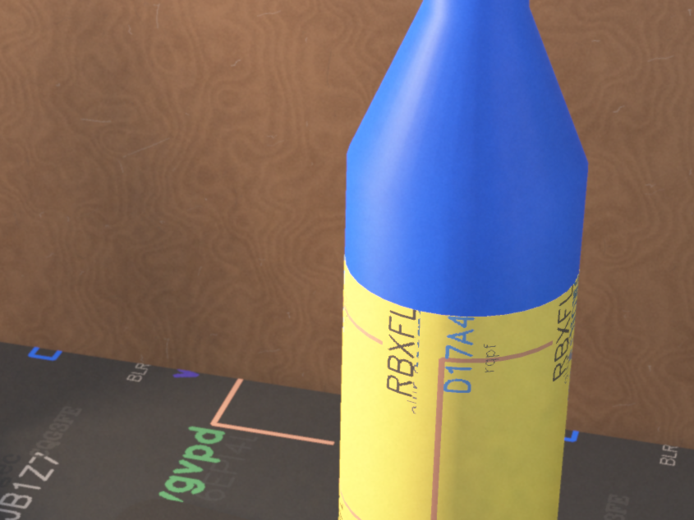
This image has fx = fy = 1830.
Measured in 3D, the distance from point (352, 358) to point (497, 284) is 6.3 cm.
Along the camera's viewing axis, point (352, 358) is 59.2 cm out.
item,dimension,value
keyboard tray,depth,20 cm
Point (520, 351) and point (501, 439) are 3.2 cm apart.
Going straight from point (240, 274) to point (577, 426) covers 16.6 cm.
